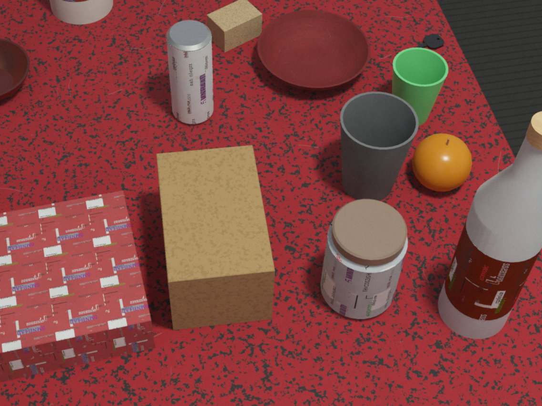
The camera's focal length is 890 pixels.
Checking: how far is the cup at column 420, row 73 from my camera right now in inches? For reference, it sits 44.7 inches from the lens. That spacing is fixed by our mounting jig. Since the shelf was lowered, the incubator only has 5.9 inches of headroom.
44.7 inches
